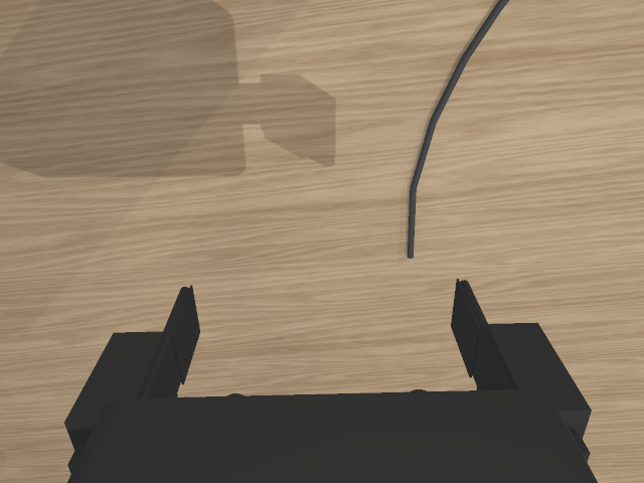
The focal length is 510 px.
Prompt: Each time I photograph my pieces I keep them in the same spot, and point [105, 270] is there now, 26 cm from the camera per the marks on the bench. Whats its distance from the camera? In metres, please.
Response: 0.26 metres from the camera.

